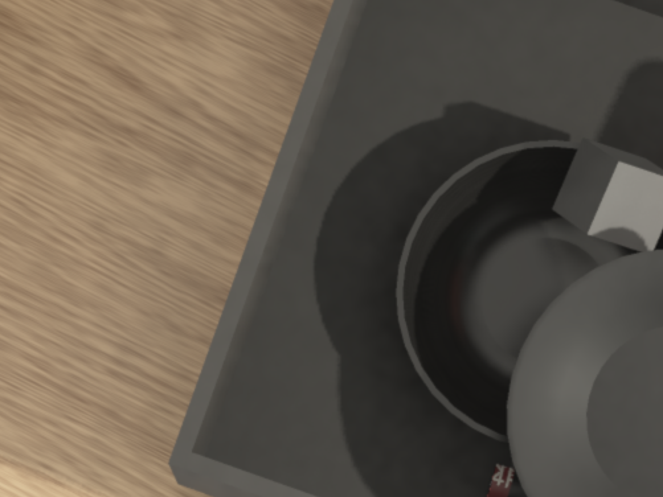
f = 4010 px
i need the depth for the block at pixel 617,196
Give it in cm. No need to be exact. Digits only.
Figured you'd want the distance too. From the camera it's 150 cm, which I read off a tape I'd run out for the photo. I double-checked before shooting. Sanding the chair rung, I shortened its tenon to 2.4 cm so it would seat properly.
150
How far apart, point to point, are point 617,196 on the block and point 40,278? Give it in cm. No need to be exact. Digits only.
23
